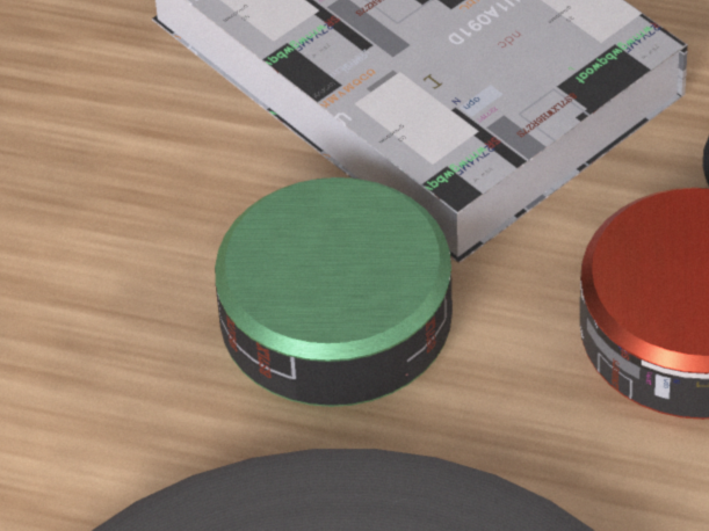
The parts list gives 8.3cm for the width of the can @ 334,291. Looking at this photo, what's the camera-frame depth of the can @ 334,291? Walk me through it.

Real span ≈ 8.3 cm (given)
Edge pixels: (217, 297), (451, 287)
Apparent span = √((451 - 217)² + (297 - 287)²) = 234 px
Focal length ≈ 3060 px
Depth = focal length · real span / apparent span = 3060 · 8.3 / 234 = 108.5 cm
